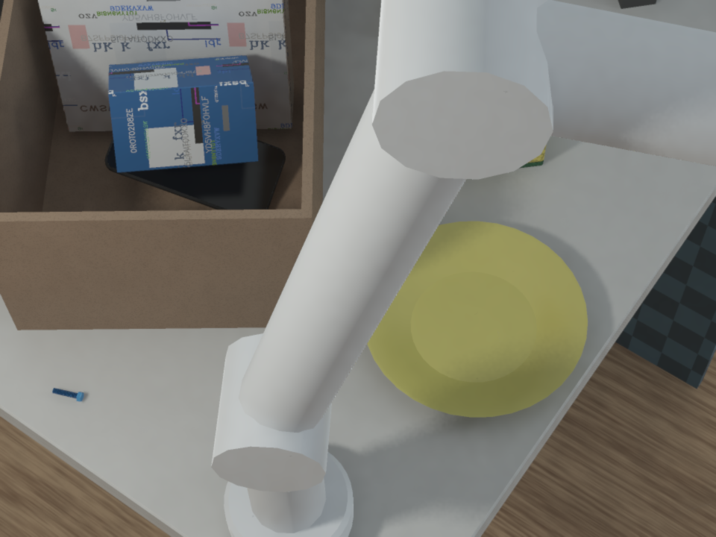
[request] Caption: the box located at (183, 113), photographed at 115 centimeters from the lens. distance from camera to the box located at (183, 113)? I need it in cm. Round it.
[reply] 115
